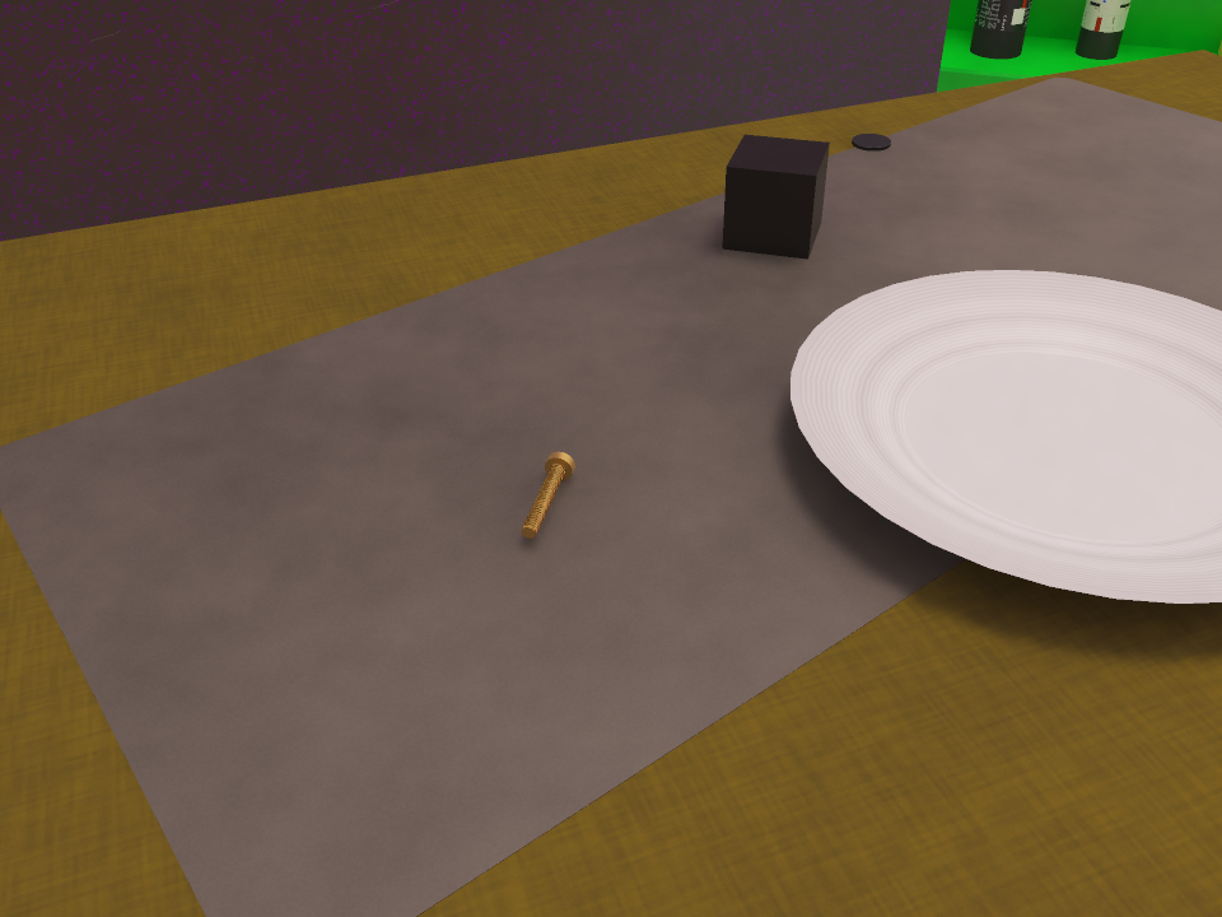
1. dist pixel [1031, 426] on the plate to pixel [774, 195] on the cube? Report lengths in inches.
Roughly 6.3 inches in a straight line.
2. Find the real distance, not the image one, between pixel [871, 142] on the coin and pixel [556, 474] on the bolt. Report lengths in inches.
Somewhere around 13.1 inches.
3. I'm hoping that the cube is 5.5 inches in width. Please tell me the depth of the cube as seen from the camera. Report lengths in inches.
The cube sits about 18.8 inches away.
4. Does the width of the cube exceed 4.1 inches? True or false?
false
